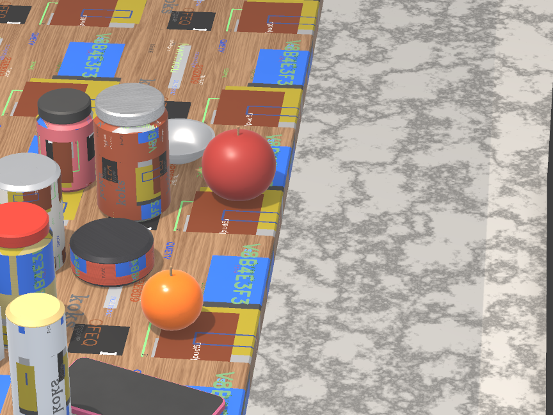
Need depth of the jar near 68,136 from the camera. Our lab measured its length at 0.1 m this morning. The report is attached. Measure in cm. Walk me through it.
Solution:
Actual span = 10.0 cm (from the question)
Endpoints: (63, 88), (67, 191)
Span in the image = √((67 - 63)² + (191 - 88)²) = 103 px
Focal length ≈ 2360 px
Distance = focal length × actual span / span in the image = 2360 × 10.0 / 103 = 229.1 cm
